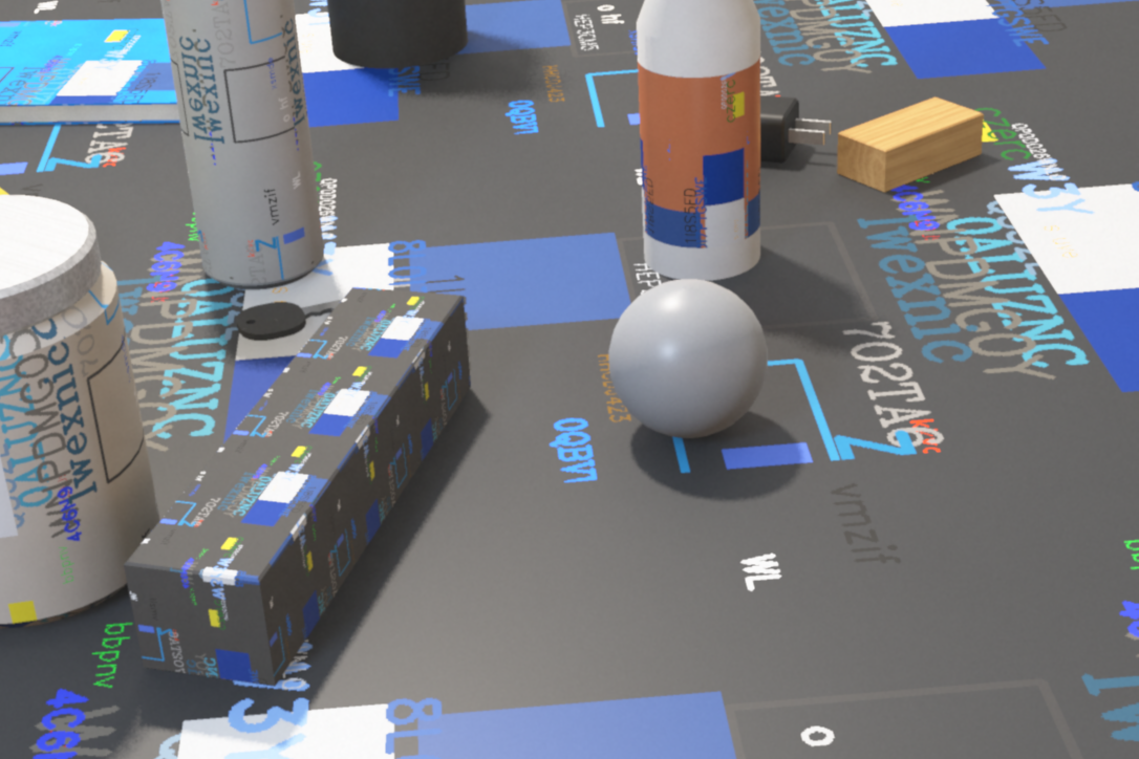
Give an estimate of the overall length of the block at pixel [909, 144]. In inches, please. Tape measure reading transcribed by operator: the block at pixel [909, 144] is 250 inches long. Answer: Roughly 2.8 inches. The 250 inches figure must have the wrong number or unit.
